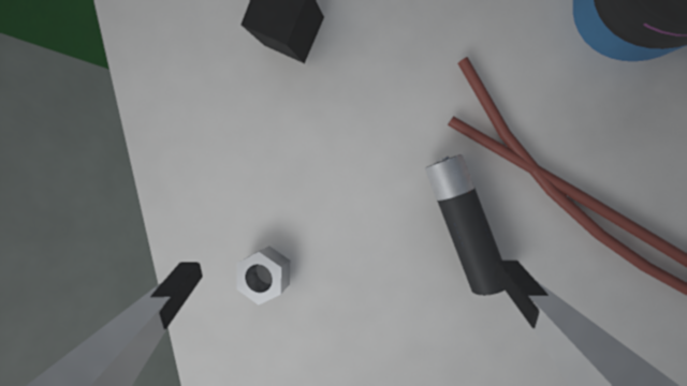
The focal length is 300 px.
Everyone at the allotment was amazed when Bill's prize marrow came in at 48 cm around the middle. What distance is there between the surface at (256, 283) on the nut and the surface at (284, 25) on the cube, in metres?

0.135

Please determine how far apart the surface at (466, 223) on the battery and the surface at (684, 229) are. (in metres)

0.098

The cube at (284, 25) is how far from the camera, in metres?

0.138

